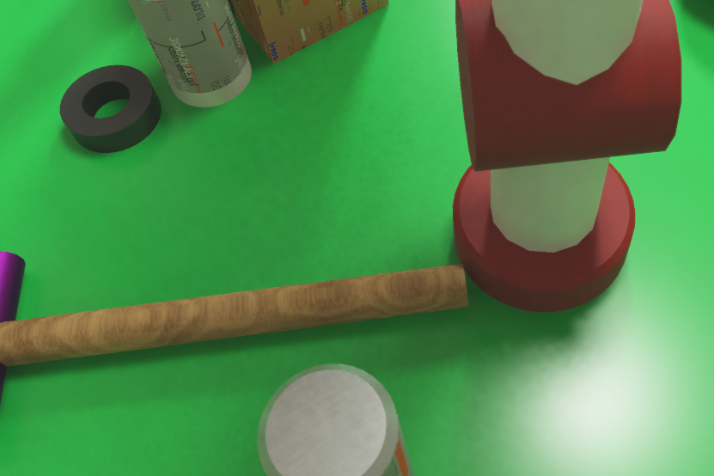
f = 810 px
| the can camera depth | 29.4cm |
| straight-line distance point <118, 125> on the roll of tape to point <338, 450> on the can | 32.5cm |
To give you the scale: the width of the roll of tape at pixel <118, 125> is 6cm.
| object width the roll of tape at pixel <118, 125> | 6cm |
